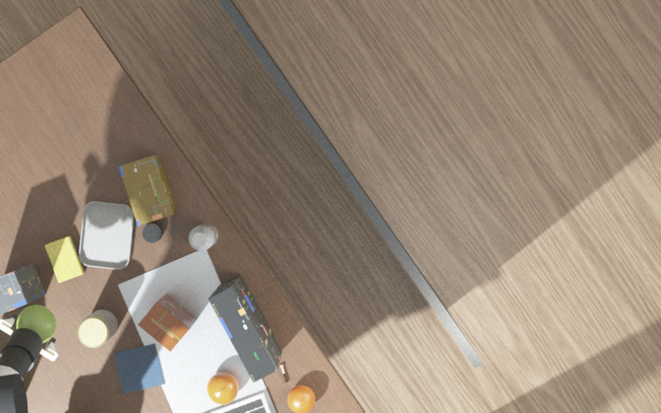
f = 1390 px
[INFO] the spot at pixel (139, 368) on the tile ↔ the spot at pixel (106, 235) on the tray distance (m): 0.3
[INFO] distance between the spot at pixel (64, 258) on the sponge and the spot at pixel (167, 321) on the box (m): 0.3
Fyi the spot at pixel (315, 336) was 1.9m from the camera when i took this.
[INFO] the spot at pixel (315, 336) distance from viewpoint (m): 1.9
